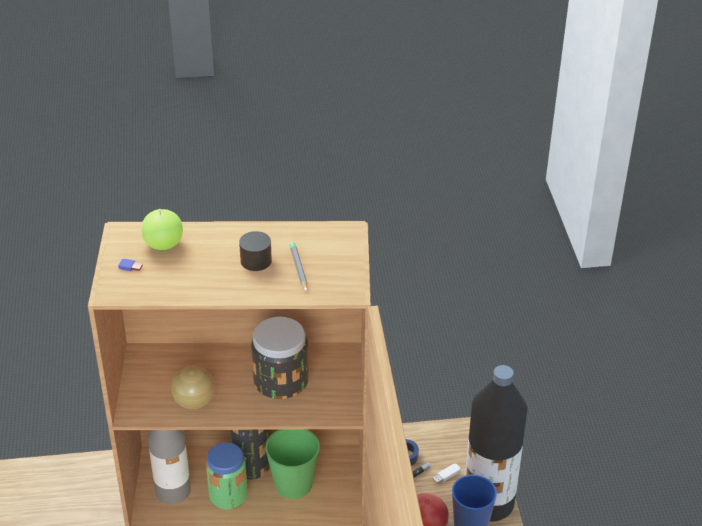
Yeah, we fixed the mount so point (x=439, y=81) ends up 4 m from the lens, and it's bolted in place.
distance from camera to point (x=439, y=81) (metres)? 4 m
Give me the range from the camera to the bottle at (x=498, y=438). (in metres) 1.9 m
